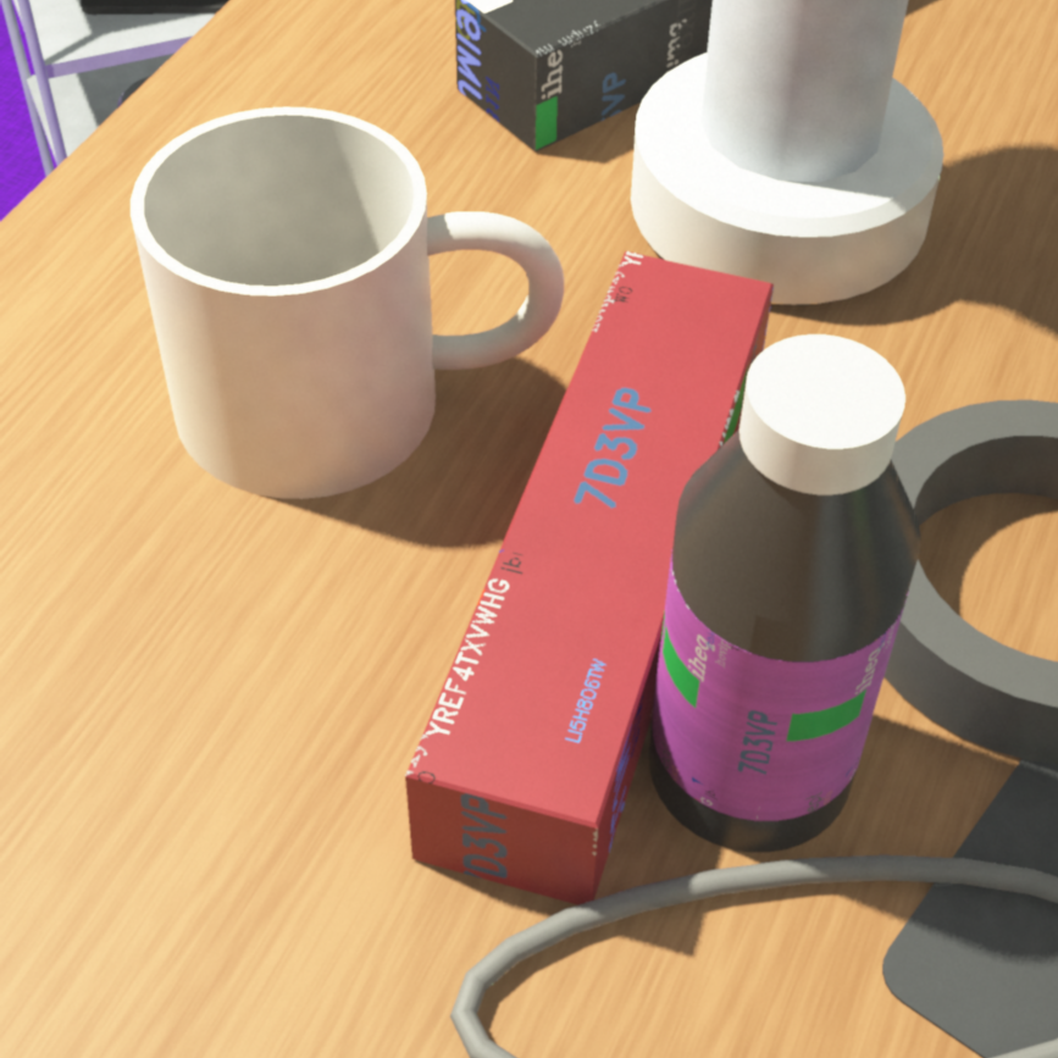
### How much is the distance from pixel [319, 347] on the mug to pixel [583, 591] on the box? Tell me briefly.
About 3.7 inches, straight-line.

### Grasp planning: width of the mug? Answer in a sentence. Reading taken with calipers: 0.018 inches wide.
Roughly 4 inches. The 0.018 inches figure must have the wrong number or unit.

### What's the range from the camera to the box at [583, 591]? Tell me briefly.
Approximately 16 inches.

